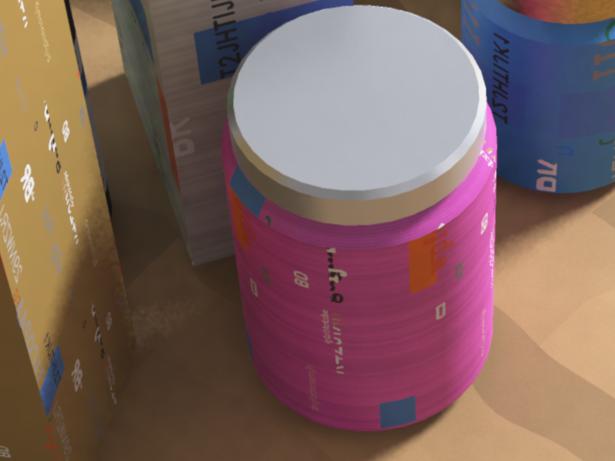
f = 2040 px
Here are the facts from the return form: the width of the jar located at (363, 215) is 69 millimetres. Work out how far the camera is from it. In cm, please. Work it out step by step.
Physical span = 6.9 cm (given)
Edge pixels: (230, 218), (494, 218)
Span in pixels = 494 − 230 = 264 px
Depth = focal length × physical span ÷ span in pixels = 2040 × 6.9 ÷ 264 = 53.3 cm
